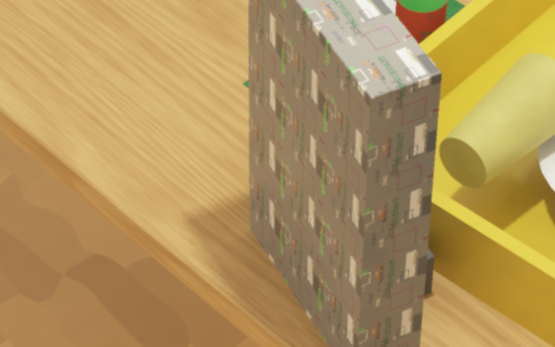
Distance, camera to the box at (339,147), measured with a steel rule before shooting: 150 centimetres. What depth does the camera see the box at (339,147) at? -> 150 centimetres.
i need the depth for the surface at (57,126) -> ~183 centimetres.
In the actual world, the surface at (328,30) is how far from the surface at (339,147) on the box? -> ~9 centimetres.
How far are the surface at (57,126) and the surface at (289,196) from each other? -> ~28 centimetres.
